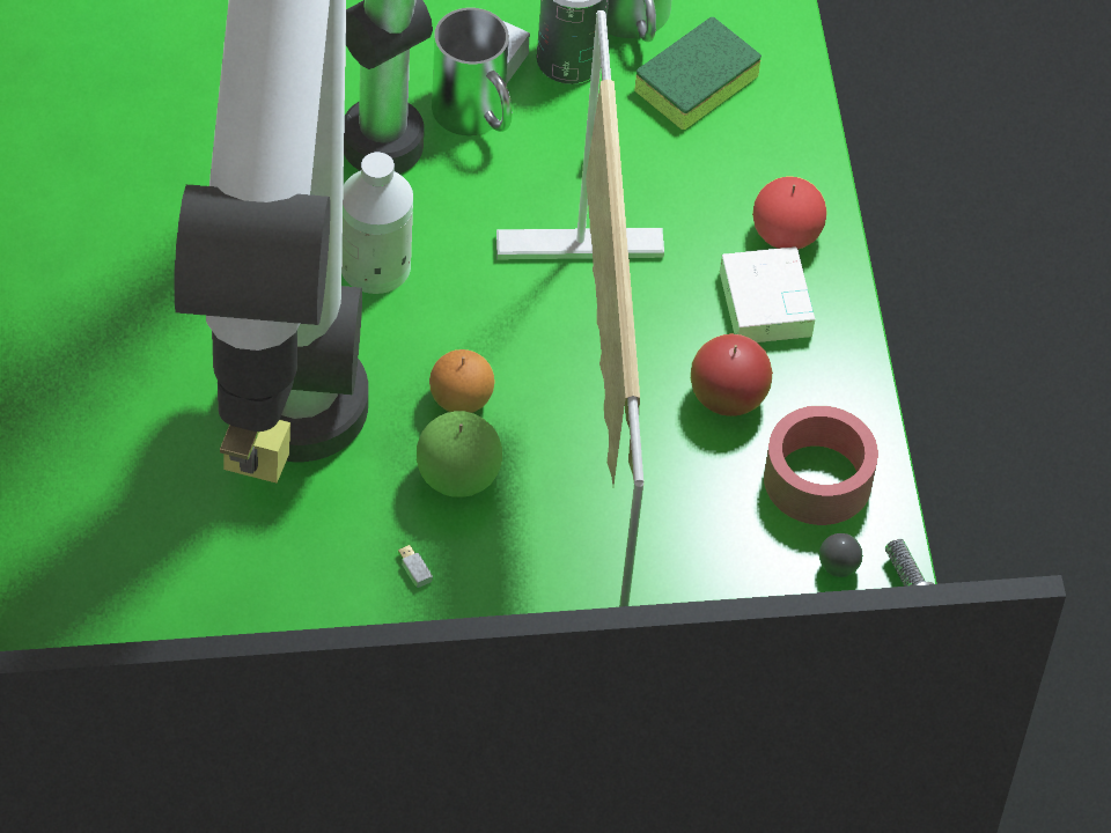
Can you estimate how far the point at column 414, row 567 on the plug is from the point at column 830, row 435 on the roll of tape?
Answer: around 0.41 m
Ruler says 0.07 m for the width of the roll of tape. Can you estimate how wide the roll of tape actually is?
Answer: 0.07 m
